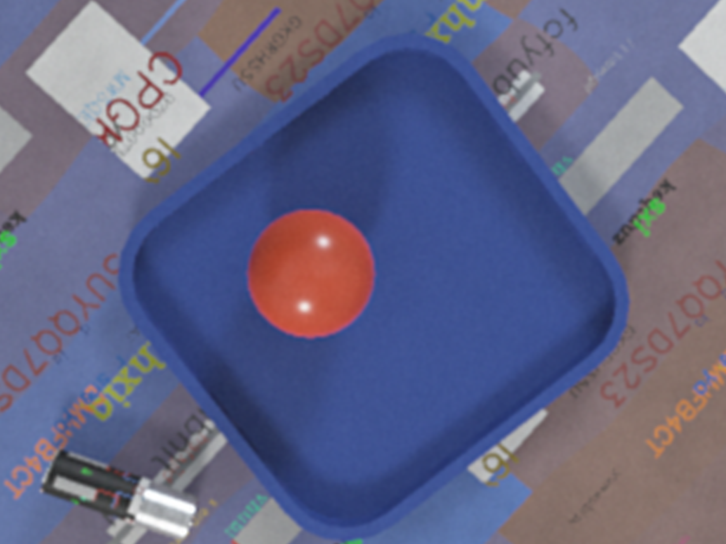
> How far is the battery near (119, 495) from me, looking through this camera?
It's roughly 17.1 inches from the lens.
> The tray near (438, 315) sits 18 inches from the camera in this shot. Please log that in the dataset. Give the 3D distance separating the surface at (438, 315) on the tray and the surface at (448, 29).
I get 5.4 inches.
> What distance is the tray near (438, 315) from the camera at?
From what you told me, 18 inches.
